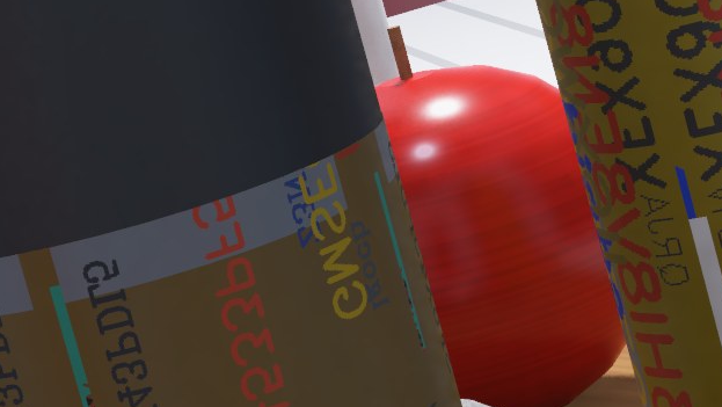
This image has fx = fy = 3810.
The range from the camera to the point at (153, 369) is 40.3 centimetres.
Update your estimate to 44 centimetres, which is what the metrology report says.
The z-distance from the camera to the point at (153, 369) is 44 centimetres.
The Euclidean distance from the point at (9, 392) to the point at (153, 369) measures 1.8 centimetres.
